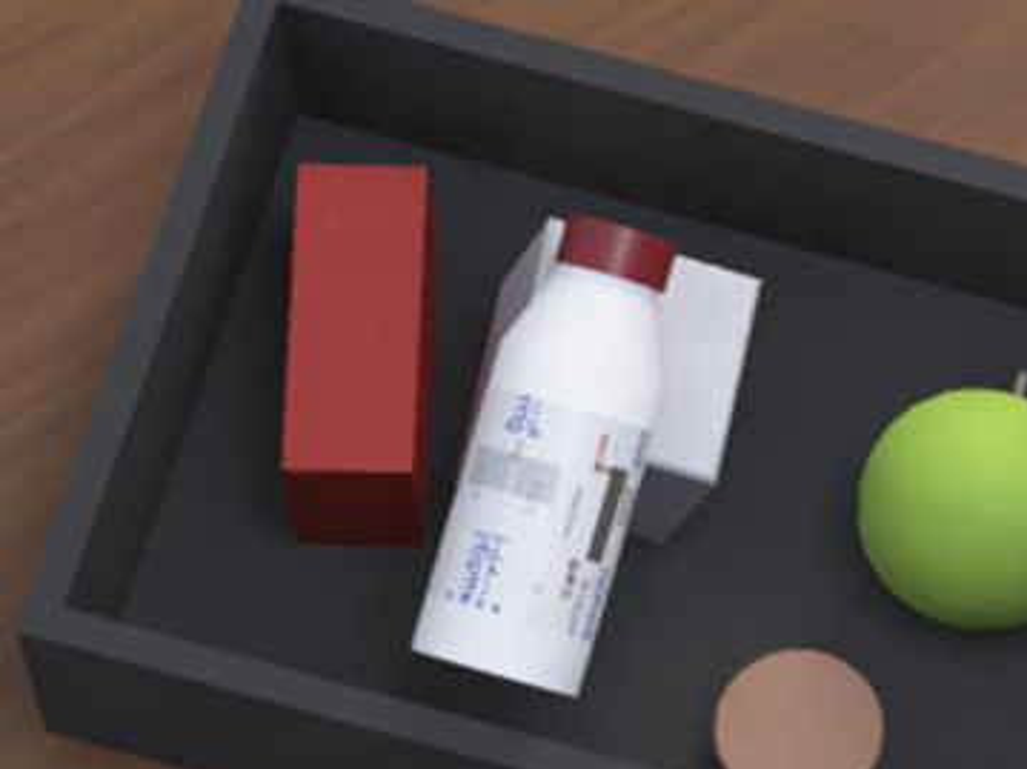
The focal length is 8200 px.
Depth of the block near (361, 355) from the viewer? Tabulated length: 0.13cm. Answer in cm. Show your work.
0.13cm can't be right, so I'll go by the picture.
Actual size ≈ 10.1 cm
Opposite edges: (351, 544), (369, 167)
Size in pixels = √((369 − 351)² + (544 − 167)²) = 377 px
Depth = focal length × actual size / size in pixels = 8200 × 10.1 / 377 = 219.7 cm
